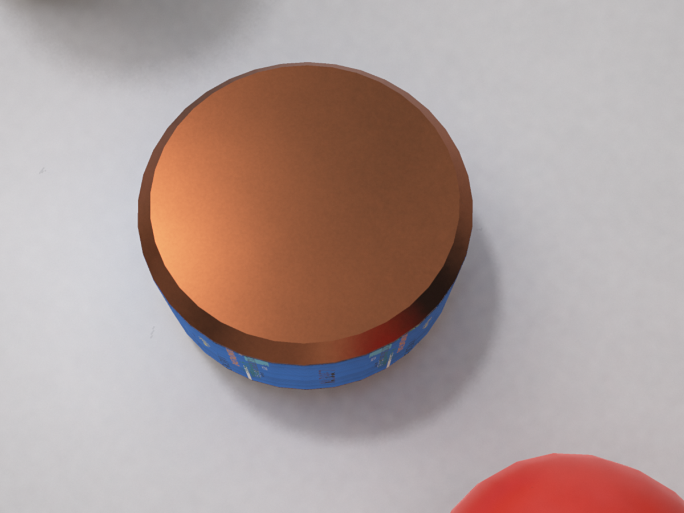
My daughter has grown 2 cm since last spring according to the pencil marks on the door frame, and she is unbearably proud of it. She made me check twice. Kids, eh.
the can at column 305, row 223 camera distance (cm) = 19
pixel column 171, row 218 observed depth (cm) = 19
